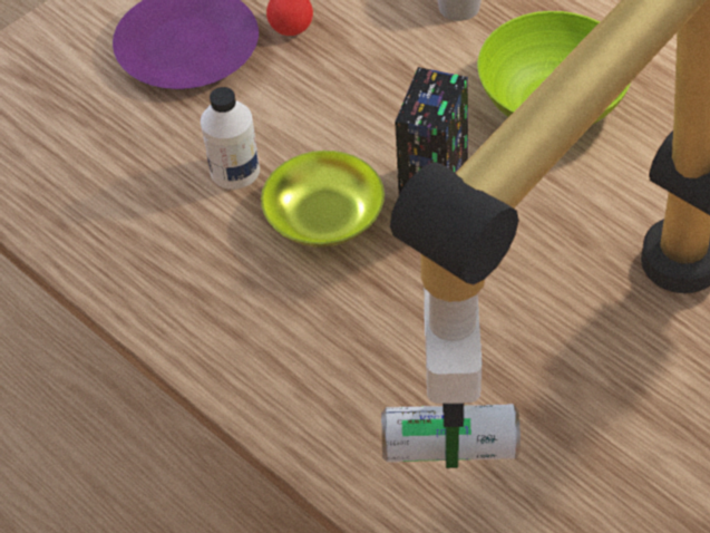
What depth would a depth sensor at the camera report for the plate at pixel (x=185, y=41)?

7 ft

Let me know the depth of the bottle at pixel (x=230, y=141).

6.2 ft

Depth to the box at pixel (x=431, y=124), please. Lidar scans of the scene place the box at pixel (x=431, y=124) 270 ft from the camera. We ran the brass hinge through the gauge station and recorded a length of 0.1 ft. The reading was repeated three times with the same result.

About 5.9 ft, going by the photo. Is 270 ft a typo?

